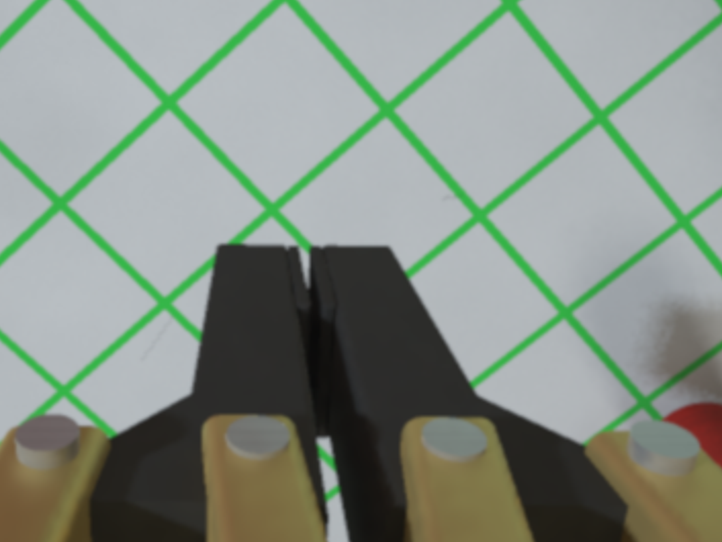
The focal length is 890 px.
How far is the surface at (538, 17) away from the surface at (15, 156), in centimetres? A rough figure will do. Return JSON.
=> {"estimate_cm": 10}
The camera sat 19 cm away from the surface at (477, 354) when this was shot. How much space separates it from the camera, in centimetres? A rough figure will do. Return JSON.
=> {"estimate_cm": 19}
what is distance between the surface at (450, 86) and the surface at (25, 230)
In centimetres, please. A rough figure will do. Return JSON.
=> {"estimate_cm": 8}
